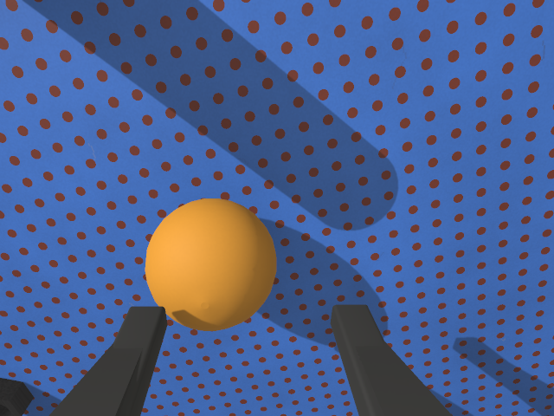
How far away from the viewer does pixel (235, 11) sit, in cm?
Around 10 cm.

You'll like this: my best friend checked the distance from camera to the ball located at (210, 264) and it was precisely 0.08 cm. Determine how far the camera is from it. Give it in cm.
It looks closer to 9 cm, so I'd double-check that 0.08 cm.

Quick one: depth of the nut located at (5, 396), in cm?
I'd estimate 14 cm.

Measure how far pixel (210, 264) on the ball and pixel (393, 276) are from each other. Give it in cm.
I get 9 cm.

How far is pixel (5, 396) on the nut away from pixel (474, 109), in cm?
Roughly 23 cm.

